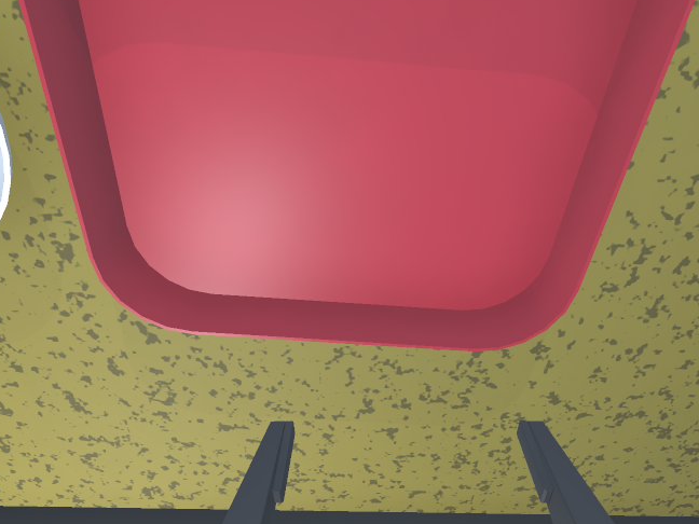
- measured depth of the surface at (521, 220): 264mm
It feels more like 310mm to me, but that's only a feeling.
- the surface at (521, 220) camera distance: 264mm
